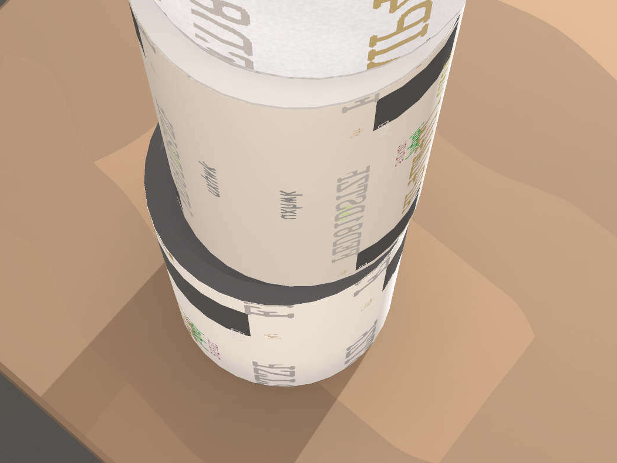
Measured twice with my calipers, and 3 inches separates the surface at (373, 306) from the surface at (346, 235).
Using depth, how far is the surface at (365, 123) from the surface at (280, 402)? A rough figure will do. 7 inches
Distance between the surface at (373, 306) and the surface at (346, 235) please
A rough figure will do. 3 inches
